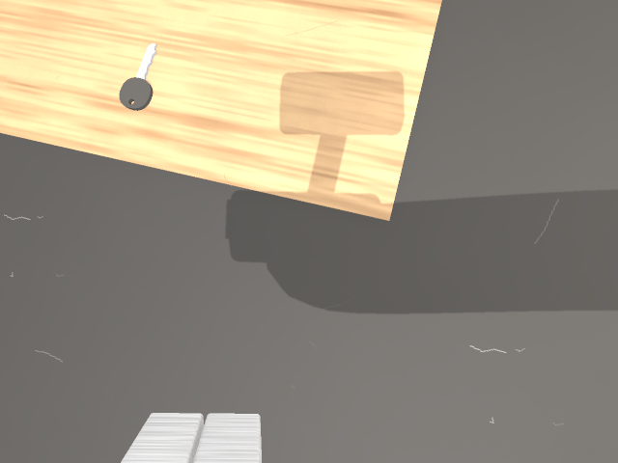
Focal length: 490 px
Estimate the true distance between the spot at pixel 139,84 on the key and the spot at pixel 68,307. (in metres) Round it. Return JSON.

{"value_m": 0.15}

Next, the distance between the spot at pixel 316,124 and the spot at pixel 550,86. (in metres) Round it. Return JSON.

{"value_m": 0.14}

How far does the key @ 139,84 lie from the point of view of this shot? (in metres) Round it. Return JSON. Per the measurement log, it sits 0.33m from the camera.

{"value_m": 0.33}

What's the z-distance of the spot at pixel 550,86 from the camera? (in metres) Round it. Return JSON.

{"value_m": 0.3}

